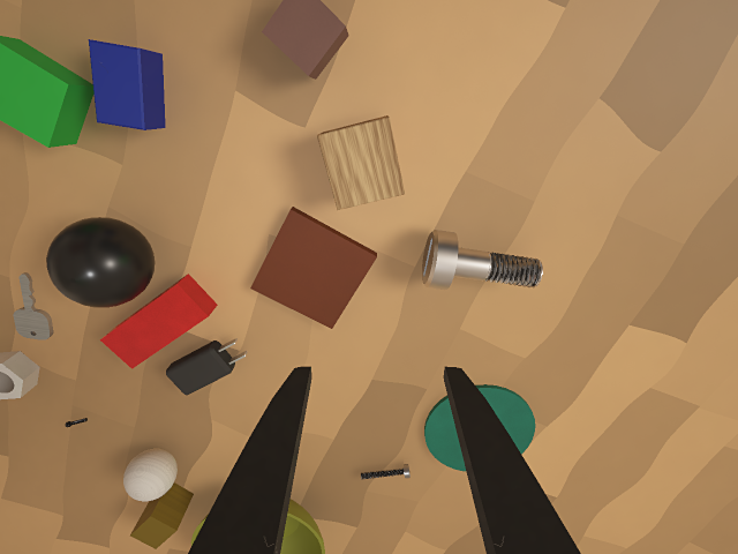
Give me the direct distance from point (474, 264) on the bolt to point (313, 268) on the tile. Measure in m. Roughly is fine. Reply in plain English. Taking depth into account, point (474, 264) on the bolt and point (313, 268) on the tile are 0.11 metres apart.
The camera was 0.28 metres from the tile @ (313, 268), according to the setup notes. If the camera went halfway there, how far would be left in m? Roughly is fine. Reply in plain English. That would be 0.14 metres.
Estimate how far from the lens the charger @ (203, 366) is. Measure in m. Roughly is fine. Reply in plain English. Relative to the camera, the charger @ (203, 366) sits at a depth of 0.3 metres.
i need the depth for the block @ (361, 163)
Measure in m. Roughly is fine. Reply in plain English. Along the camera's viewing axis, the block @ (361, 163) is 0.23 metres out.
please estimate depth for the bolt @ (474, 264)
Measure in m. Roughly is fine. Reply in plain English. The camera is separated from the bolt @ (474, 264) by 0.26 metres.
